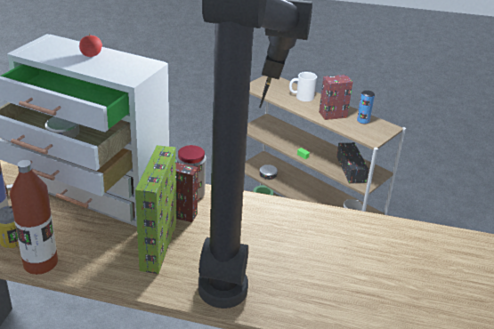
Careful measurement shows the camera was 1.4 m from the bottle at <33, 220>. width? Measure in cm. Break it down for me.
Distance = 140.0 cm, as given
Endpoints: (14, 220), (50, 214)
Apparent size = sqrt((50 - 14)^2 + (220 - 214)^2) = 36 px
Focal length: about 590 px
True size = distance * apparent size / focal length = 140.0 * 36 / 590 = 8.5 cm
